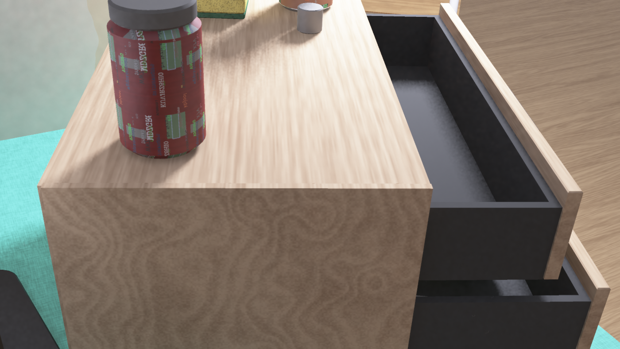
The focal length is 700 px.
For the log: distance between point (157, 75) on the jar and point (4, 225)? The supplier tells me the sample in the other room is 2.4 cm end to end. 56.7 cm
